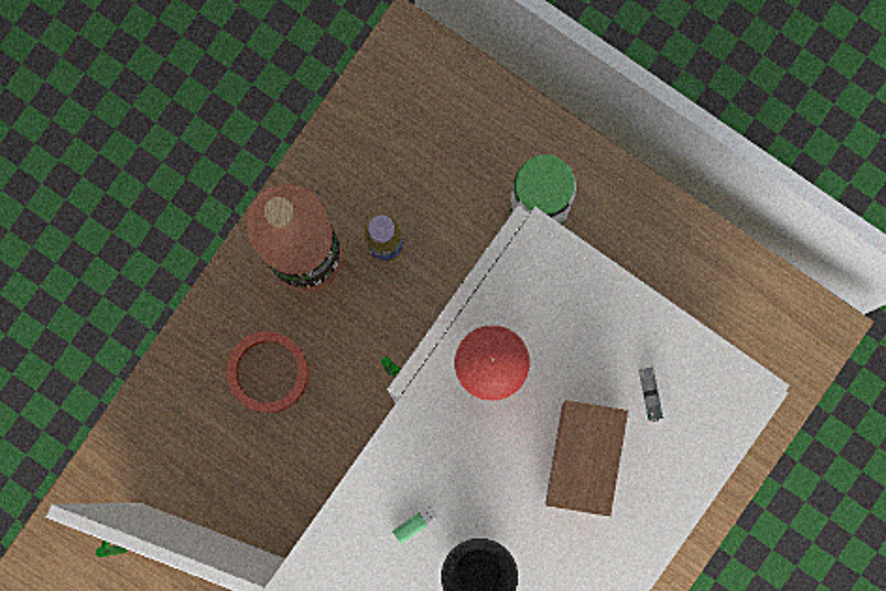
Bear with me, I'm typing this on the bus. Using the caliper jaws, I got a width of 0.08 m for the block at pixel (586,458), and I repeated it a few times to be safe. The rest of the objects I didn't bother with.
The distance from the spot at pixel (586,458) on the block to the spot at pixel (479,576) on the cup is 0.21 m.
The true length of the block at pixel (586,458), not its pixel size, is 0.13 m.
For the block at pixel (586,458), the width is 0.08 m.
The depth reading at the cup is 2.01 m.
